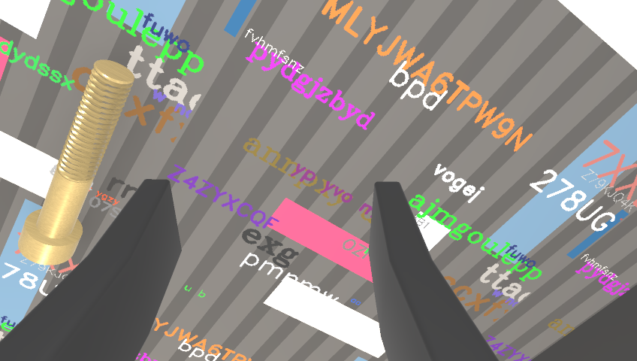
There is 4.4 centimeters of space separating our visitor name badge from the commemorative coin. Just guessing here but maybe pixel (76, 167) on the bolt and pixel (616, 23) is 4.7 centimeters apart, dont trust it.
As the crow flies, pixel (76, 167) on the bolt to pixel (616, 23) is 17.1 centimeters.
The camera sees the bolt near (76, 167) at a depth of 14.9 centimeters.
